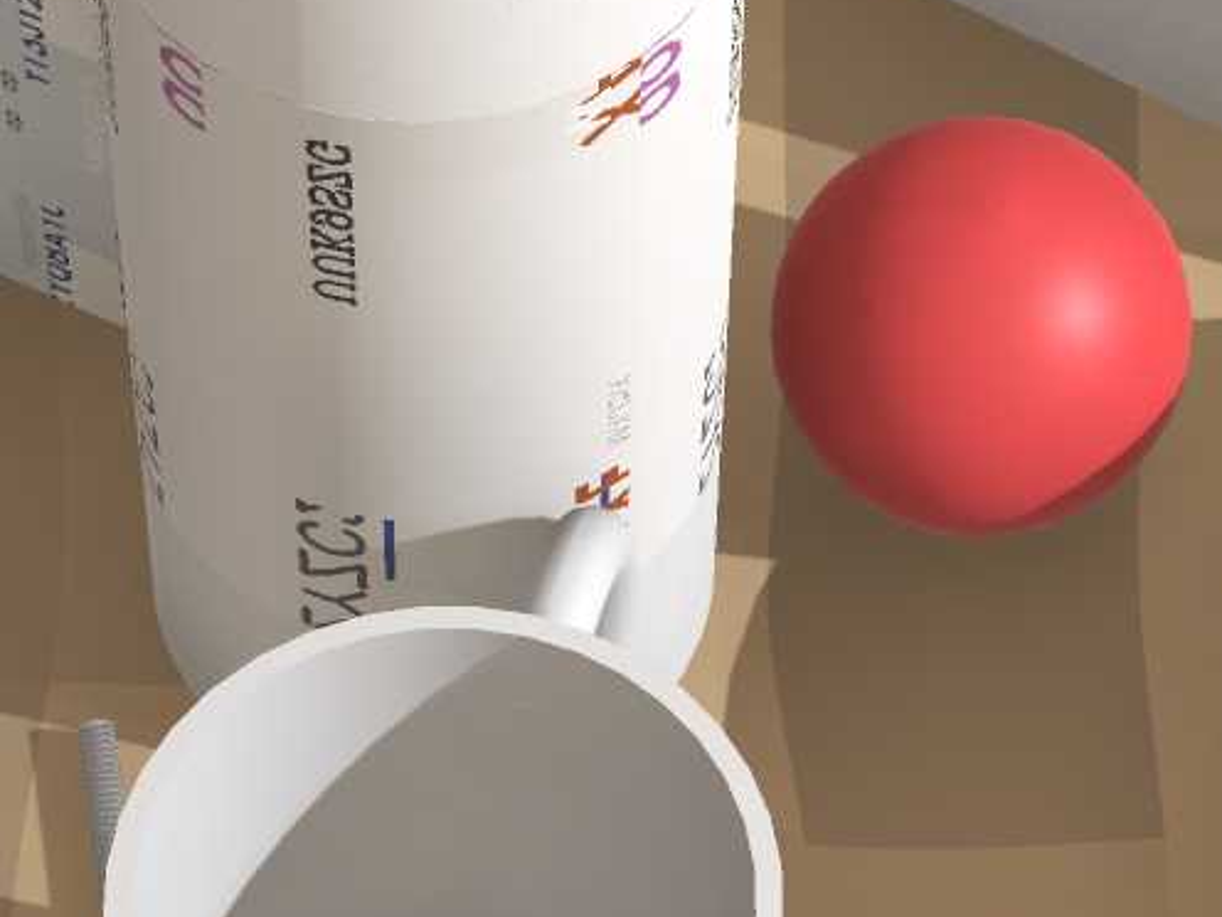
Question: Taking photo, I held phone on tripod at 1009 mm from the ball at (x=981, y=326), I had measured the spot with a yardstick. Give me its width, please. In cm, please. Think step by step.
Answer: Distance from the camera = 100.9 cm (as stated)
Edges: (772, 326), (1191, 326)
Size in pixels = 1191 - 772 = 419 px
Focal length ≈ 5710 px
Physical size = distance from the camera × size in pixels / focal length = 100.9 × 419 / 5710 = 7.4 cm
